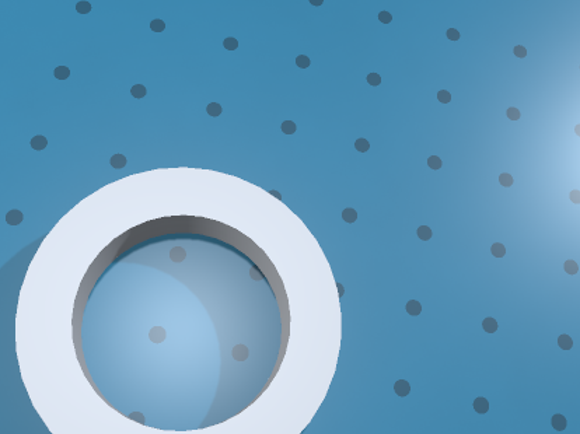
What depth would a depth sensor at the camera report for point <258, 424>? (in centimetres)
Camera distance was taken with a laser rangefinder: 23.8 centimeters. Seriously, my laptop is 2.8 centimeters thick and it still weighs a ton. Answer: From what you told me, 23.8 centimeters.
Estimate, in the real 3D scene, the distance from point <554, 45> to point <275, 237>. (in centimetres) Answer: It comes to 17 centimeters.
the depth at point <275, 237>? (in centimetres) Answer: The camera is 25.8 centimeters from point <275, 237>.
